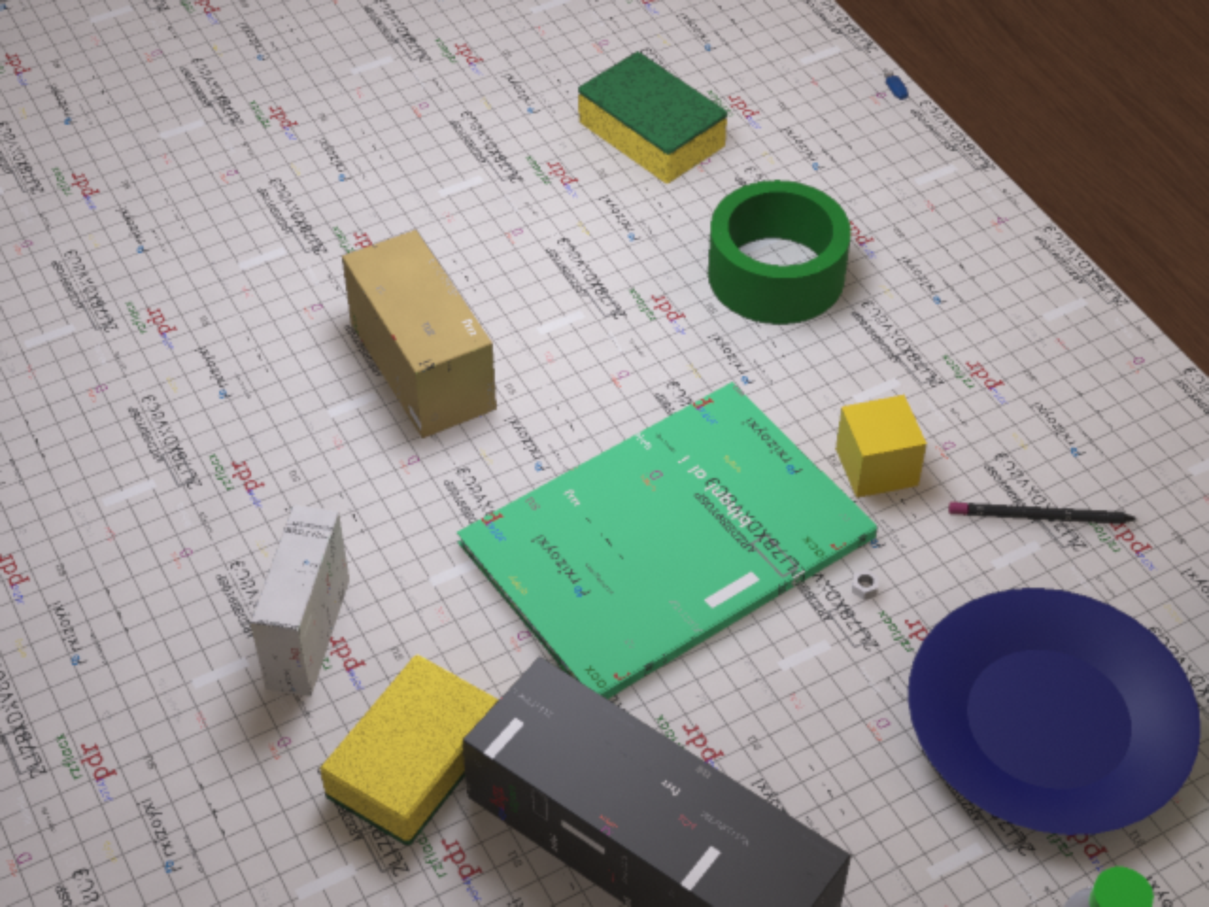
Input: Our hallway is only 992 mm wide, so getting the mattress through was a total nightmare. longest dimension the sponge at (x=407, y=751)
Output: 102 mm.
